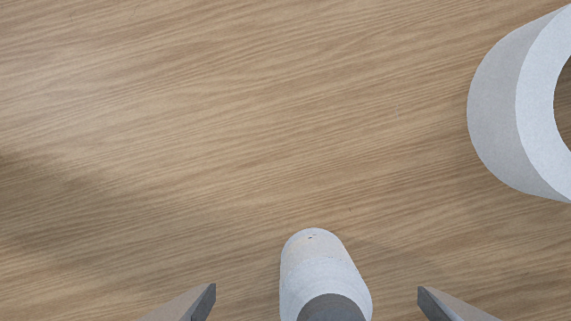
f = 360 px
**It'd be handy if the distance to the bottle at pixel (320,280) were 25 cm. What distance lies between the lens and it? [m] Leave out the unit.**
0.158

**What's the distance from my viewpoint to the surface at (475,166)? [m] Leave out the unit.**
0.231

